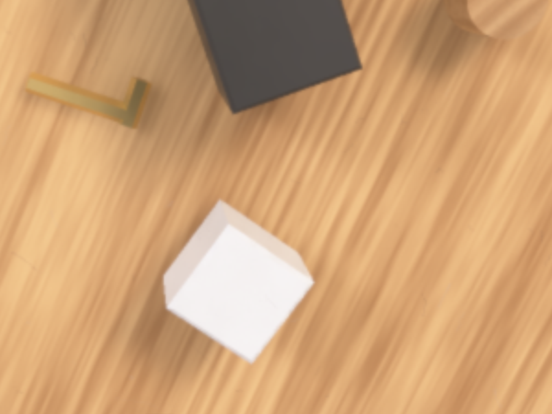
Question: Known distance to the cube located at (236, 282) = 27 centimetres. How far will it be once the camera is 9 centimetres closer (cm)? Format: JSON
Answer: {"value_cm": 18}

